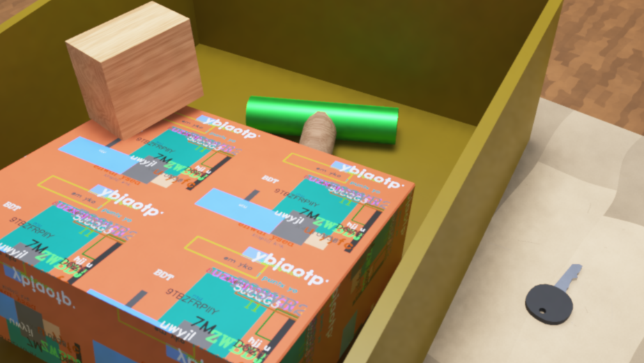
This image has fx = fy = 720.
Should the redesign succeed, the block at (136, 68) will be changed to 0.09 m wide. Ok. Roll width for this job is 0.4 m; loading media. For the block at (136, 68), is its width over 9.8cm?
No.
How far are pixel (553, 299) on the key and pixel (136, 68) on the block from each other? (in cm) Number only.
27.7
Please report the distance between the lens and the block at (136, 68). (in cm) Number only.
40.8
